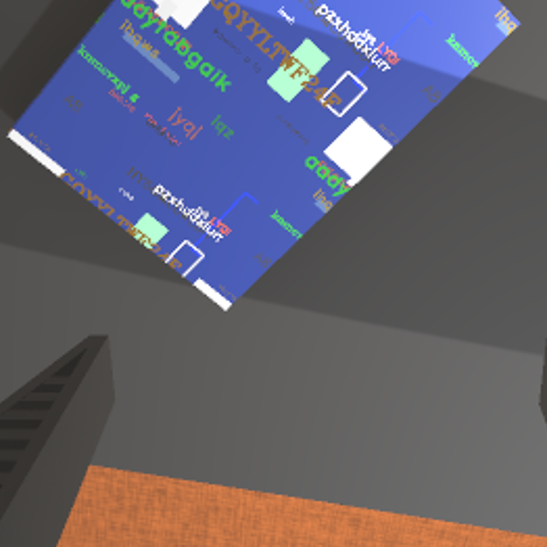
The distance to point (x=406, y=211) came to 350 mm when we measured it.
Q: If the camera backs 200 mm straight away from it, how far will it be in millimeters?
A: 550 mm
